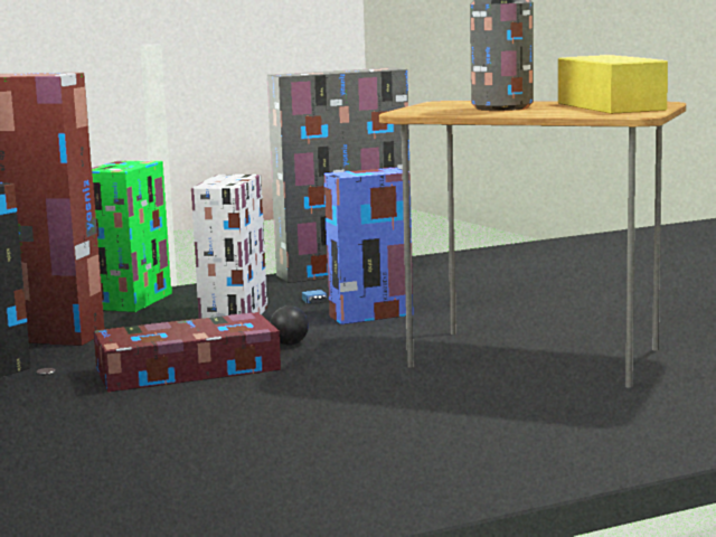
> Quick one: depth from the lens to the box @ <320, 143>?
1681 mm
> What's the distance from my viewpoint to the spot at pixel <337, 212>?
1455 mm
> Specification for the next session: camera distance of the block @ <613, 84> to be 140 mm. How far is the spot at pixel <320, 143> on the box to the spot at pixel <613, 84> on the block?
570 mm
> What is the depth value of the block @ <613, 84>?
1188 mm
